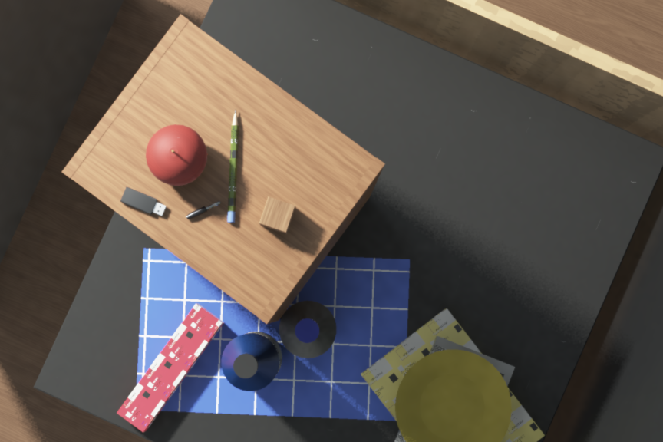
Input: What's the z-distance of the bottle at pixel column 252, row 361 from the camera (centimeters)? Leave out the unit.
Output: 167
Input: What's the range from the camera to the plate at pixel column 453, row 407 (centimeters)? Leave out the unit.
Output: 192
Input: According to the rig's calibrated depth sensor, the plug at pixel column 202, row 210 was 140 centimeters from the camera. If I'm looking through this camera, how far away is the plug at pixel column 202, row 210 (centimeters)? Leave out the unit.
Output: 140
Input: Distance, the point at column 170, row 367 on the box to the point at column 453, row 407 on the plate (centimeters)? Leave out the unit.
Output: 37
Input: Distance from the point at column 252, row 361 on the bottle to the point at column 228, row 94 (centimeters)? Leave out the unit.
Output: 32
